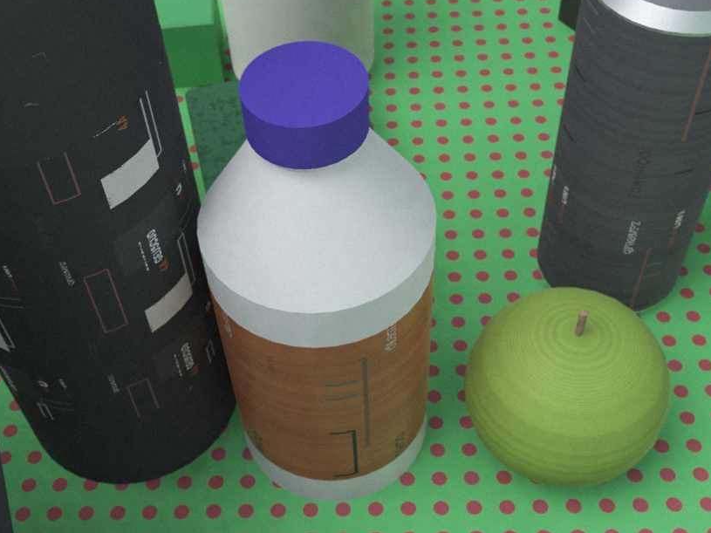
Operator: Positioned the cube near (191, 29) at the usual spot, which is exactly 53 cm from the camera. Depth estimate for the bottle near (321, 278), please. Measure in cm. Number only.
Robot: 29.6
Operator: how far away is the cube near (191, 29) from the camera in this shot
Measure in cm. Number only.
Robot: 53
